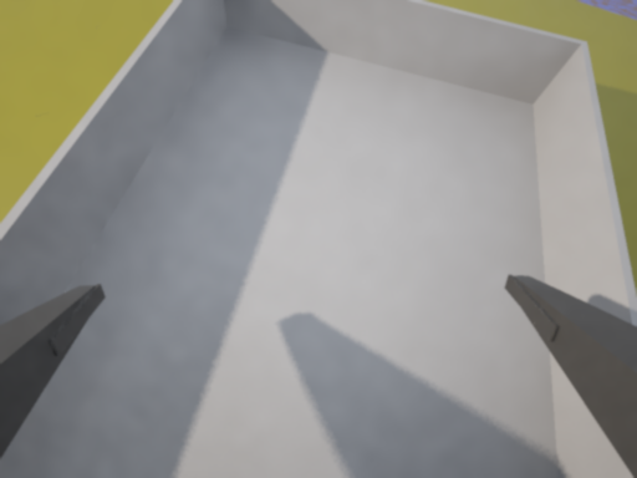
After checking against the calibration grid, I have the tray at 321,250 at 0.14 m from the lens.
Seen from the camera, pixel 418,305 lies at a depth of 0.13 m.
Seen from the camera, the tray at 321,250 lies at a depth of 0.14 m.
